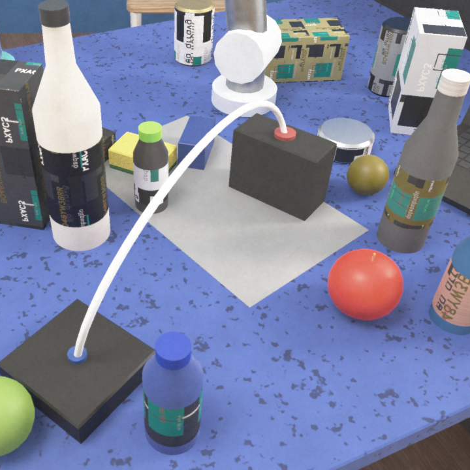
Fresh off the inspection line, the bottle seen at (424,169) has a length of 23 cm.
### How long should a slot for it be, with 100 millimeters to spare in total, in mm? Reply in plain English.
That comes to 330 millimeters.

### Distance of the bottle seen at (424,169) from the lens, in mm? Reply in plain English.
The distance between the lens and the bottle seen at (424,169) is 668 millimeters.

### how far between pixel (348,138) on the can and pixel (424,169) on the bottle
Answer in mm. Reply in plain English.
As the crow flies, pixel (348,138) on the can to pixel (424,169) on the bottle is 228 millimeters.

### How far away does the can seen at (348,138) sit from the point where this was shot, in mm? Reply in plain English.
The can seen at (348,138) is at a depth of 884 millimeters.

